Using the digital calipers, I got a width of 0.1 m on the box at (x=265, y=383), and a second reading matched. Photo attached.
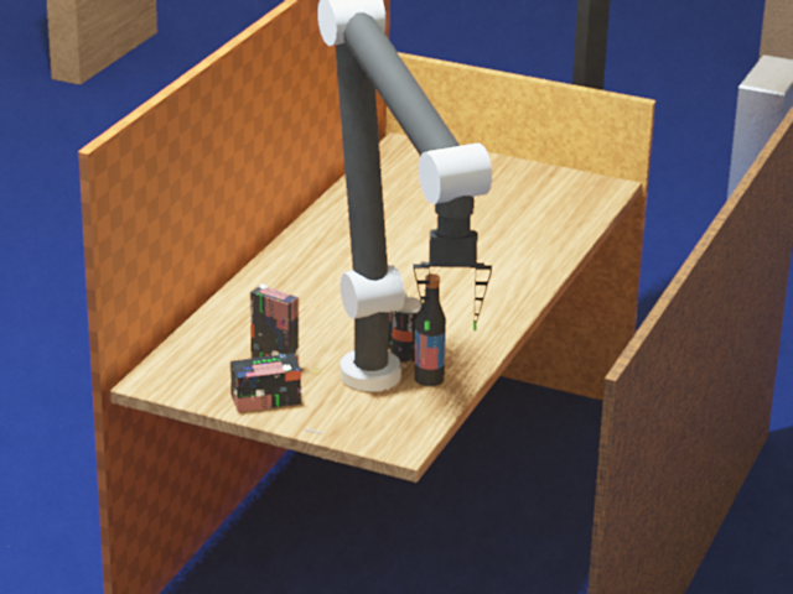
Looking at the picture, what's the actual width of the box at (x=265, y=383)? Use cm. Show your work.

Physical size = 10.0 cm, as given
No estimate is needed, so the answer is 10.0 cm.
